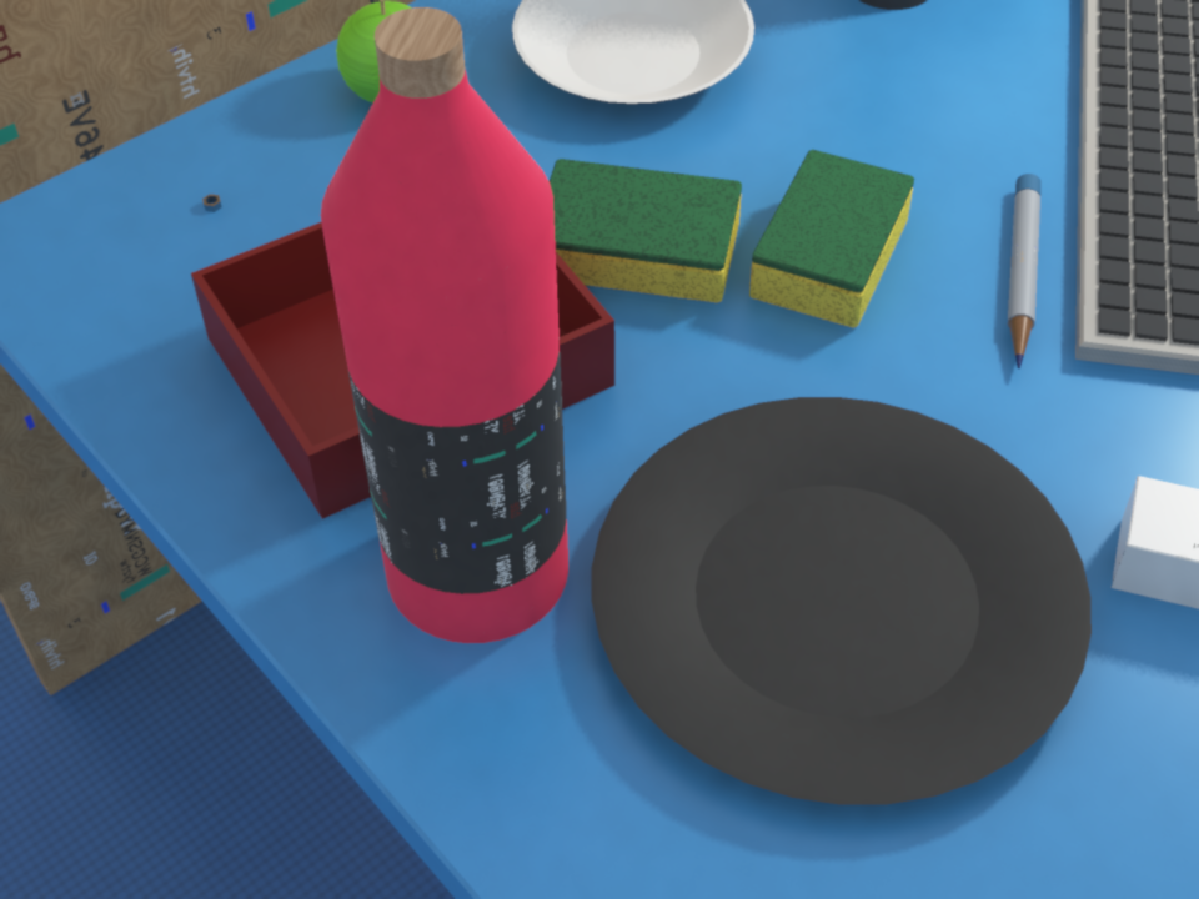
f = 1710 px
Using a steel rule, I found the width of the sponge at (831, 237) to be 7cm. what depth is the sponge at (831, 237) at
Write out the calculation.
Actual span = 7.0 cm (given)
Edge pixels: (776, 211), (887, 262)
Span in pixels = √((887 - 776)² + (262 - 211)²) = 122 px
Distance from the camera = focal length × actual span / span in pixels = 1710 × 7.0 / 122 = 98.1 cm
